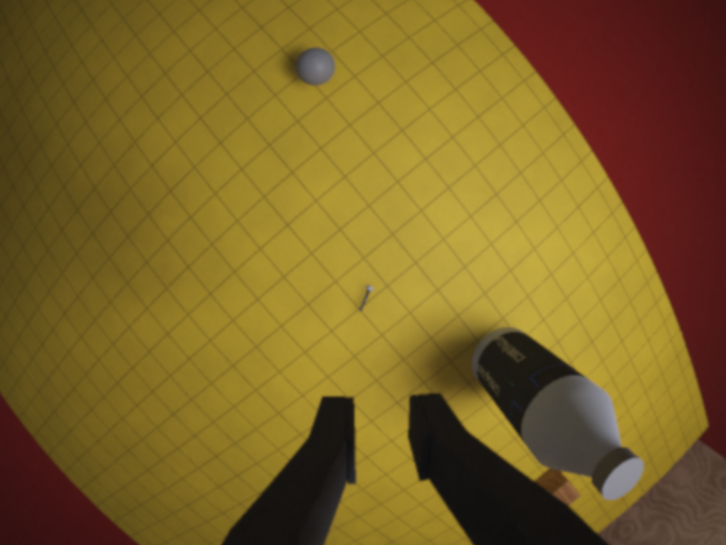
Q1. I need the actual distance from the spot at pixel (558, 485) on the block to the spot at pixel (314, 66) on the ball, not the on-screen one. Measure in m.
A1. ~0.494 m

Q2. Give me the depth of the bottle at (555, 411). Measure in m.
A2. Roughly 0.212 m from the viewpoint.

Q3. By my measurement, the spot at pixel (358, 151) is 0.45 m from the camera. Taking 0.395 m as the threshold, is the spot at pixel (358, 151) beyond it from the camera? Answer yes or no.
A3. Yes

